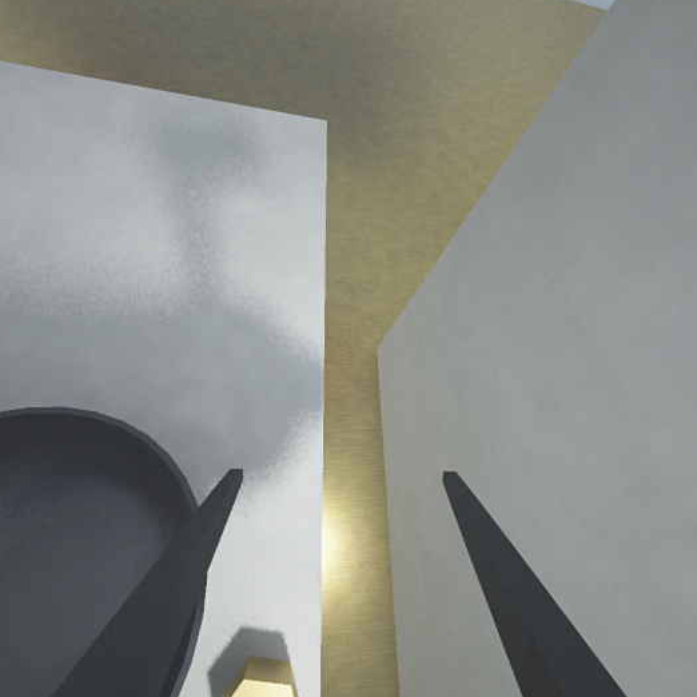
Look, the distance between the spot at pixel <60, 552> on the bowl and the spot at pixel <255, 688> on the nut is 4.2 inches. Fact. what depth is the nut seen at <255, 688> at Approximately 4.4 inches.
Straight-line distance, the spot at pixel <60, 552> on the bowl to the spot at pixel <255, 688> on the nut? 4.2 inches.
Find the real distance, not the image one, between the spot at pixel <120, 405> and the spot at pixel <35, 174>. Approximately 7.9 inches.
